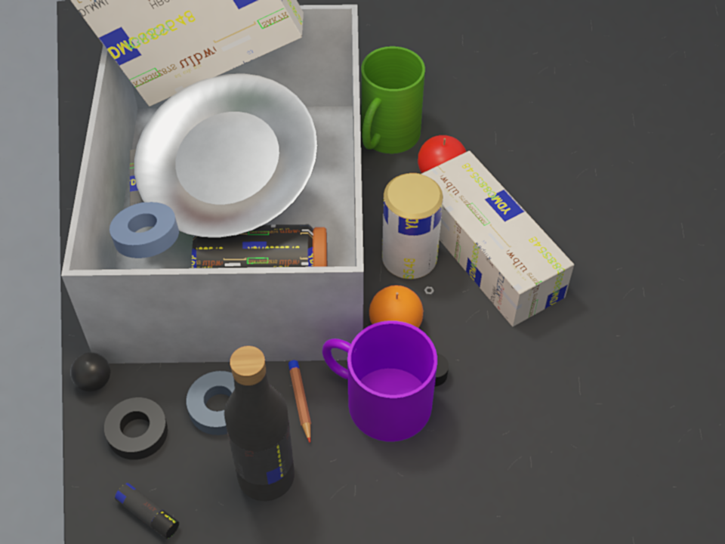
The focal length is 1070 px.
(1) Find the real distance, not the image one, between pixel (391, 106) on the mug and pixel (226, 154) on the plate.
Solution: Approx. 9 in
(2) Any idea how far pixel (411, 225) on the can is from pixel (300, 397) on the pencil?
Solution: Approx. 8.9 in
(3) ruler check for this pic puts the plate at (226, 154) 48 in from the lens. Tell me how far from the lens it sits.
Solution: 48 in
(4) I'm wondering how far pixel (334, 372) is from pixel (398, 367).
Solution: Approx. 2.9 in
